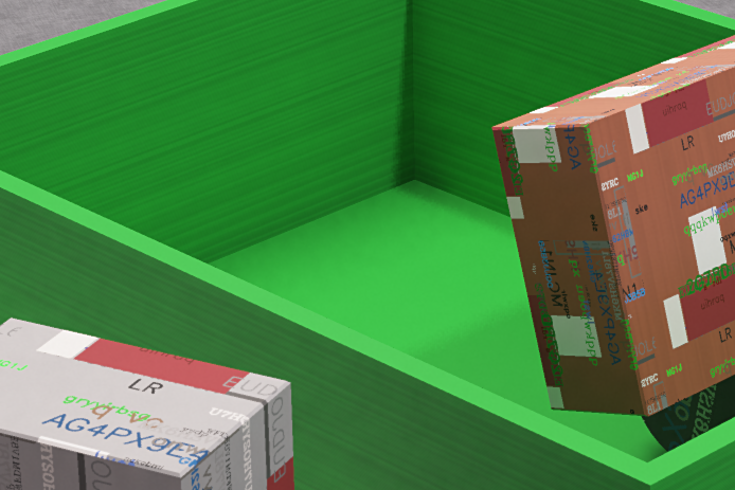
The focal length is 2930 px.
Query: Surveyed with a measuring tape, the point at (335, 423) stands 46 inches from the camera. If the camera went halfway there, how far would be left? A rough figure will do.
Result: It works out to 23 inches.
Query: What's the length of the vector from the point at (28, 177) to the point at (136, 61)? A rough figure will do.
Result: 3 inches
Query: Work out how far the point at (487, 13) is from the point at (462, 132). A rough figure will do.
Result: It comes to 3 inches.
